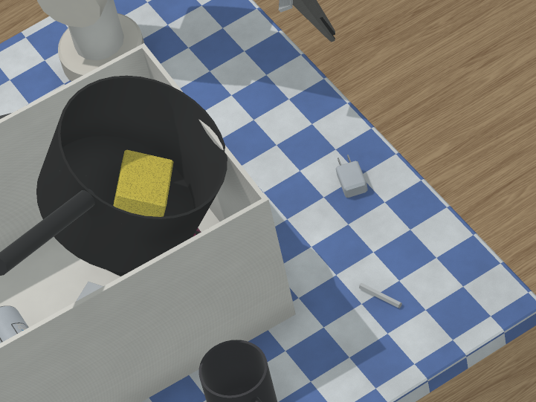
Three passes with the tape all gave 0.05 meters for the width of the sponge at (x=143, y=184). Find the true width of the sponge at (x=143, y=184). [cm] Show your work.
Actual span ≈ 5.0 cm (as stated)
So the width is 5.0 cm.
